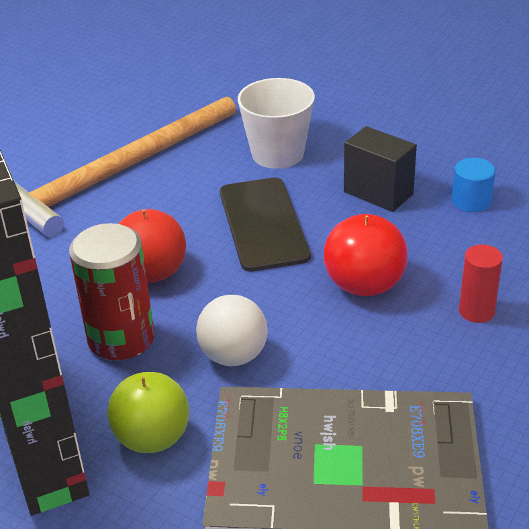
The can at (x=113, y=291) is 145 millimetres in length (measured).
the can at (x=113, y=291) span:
145 millimetres
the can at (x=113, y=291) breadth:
70 millimetres
